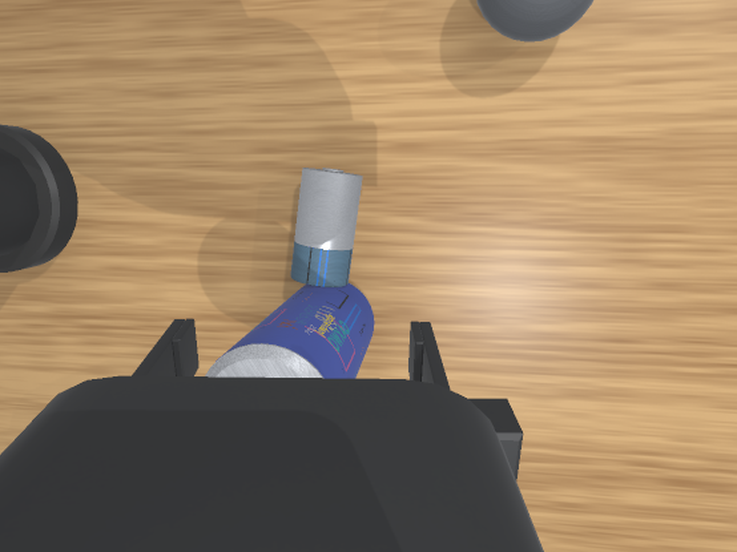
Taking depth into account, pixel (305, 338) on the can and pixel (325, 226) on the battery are 8.8 cm apart.
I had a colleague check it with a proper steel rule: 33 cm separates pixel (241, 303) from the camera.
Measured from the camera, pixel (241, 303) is 33 cm away.
